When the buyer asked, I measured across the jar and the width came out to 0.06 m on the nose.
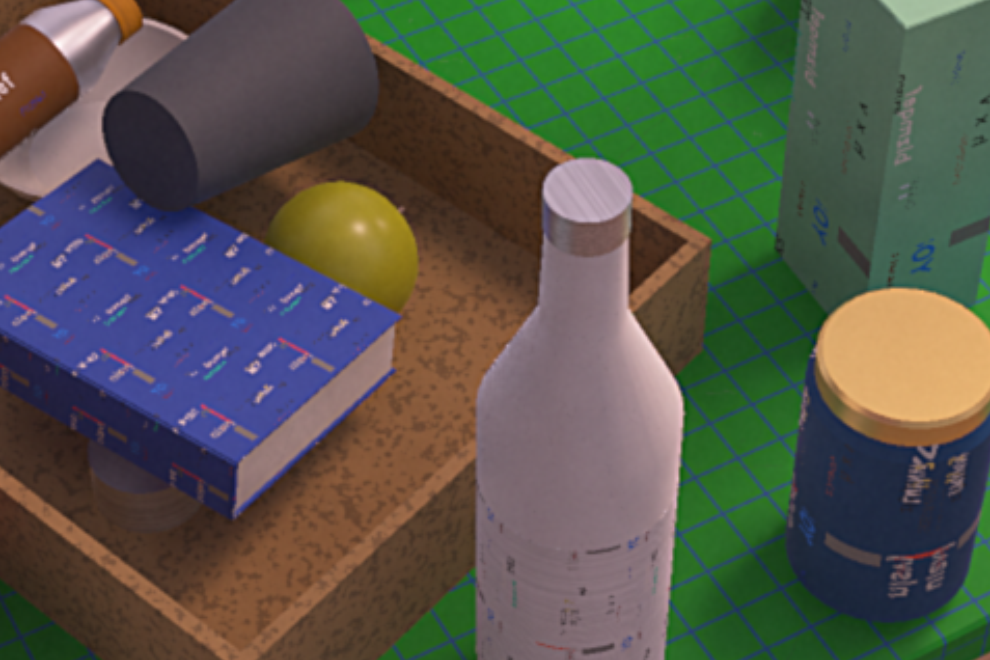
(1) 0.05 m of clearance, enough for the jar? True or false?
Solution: False.
